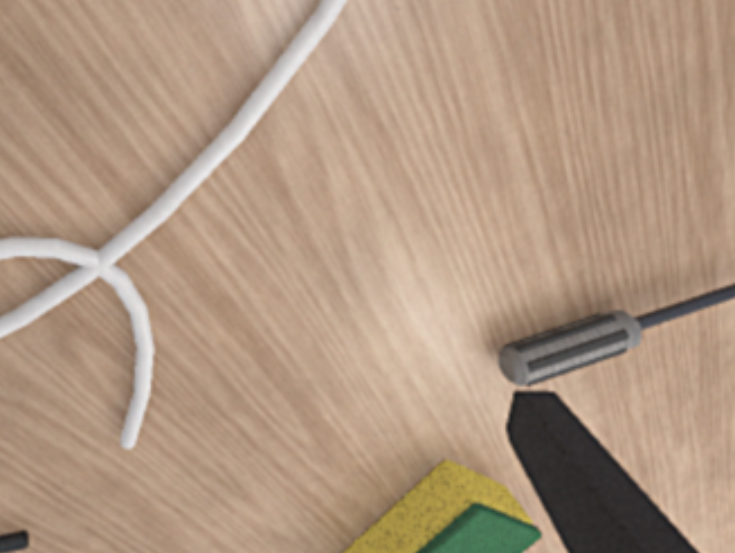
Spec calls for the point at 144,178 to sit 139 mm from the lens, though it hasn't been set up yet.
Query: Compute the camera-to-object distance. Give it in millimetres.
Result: 167
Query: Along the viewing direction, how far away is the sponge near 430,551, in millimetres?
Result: 310
